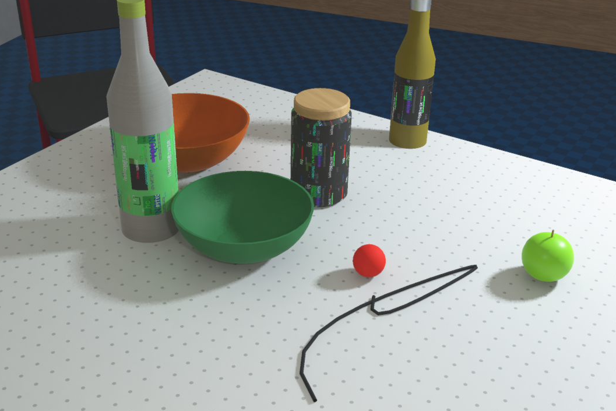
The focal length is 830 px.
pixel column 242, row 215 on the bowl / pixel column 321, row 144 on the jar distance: 14 cm
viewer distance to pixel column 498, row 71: 408.4 cm
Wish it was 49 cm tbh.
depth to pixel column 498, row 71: 408.4 cm
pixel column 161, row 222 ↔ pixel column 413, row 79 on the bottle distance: 44.2 cm
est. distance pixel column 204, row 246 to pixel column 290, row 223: 14.2 cm
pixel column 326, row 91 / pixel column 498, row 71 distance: 314.8 cm
